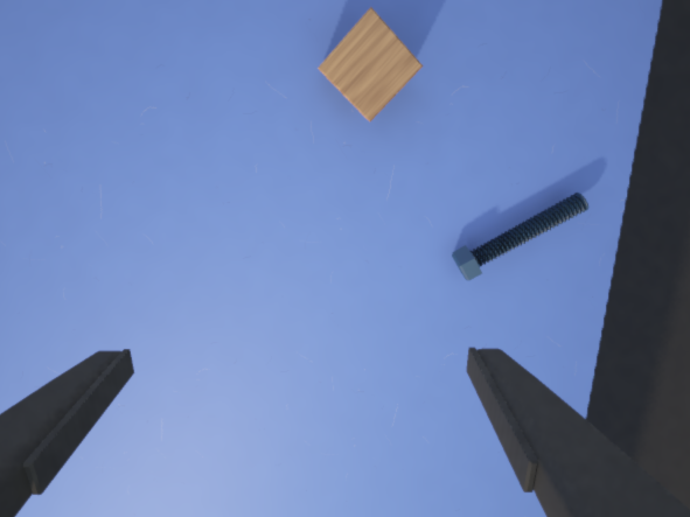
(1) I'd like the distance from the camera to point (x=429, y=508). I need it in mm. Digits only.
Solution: 455
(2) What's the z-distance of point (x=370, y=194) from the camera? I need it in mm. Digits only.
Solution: 332
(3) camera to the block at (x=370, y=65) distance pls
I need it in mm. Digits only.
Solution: 258
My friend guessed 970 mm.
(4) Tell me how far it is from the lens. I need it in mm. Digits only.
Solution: 258
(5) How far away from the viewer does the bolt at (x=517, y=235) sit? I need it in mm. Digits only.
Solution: 329
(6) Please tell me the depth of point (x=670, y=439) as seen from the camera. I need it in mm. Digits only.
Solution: 741
